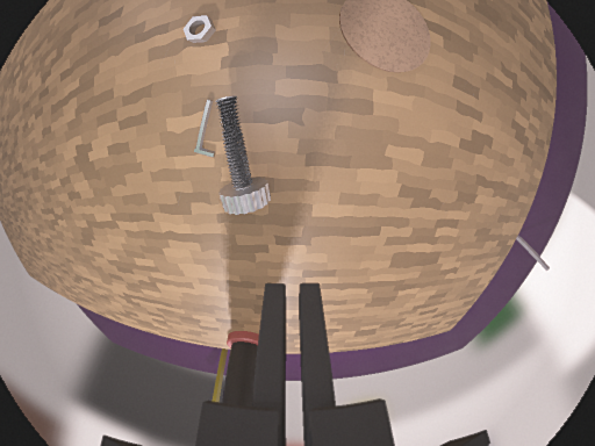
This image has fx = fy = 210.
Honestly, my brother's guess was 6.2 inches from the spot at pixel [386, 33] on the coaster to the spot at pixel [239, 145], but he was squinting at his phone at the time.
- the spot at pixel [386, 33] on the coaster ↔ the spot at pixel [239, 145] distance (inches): 7.1
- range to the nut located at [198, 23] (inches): 4.5
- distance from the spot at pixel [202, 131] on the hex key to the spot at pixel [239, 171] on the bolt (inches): 2.4
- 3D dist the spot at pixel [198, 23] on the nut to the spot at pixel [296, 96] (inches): 5.1
